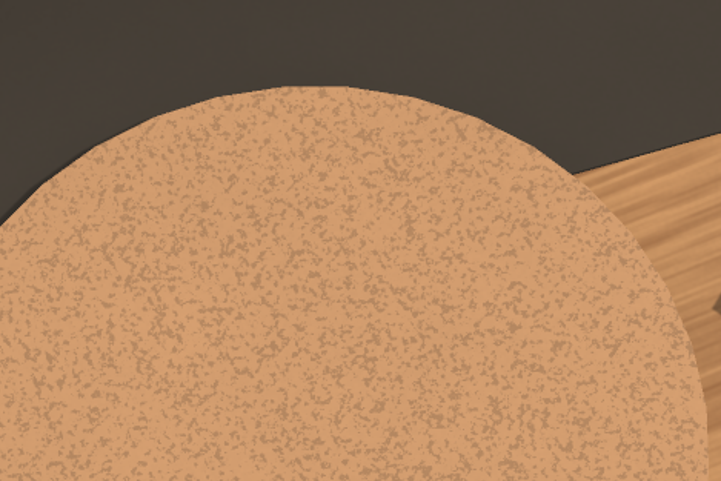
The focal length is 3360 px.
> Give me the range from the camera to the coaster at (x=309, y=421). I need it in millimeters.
About 437 millimetres from the camera.
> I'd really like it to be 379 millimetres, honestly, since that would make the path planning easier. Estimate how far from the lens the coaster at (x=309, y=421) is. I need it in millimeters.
That's 437 millimetres.
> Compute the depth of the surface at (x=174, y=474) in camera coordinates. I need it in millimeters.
The camera is 434 millimetres from the surface at (x=174, y=474).
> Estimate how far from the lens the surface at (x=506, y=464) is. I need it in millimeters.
About 434 millimetres.
